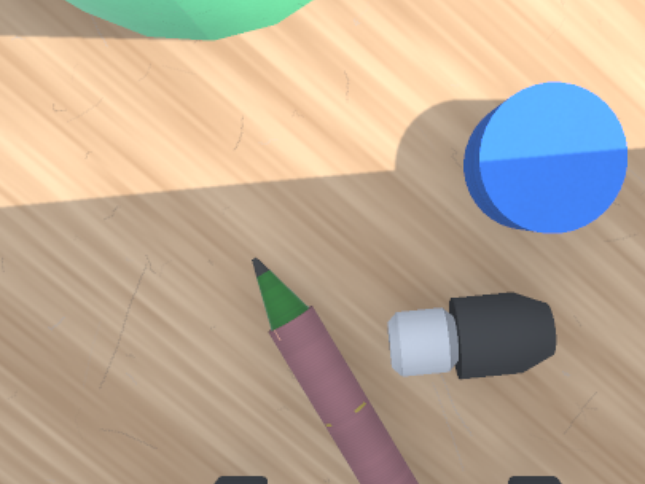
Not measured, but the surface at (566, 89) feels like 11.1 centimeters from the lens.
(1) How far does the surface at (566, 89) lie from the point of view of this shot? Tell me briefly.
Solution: Its depth is about 12.8 centimeters.
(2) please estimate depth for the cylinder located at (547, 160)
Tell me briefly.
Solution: Looks like 12.9 centimeters.
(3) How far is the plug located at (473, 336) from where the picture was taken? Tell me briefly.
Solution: I'd say 13.5 centimeters.
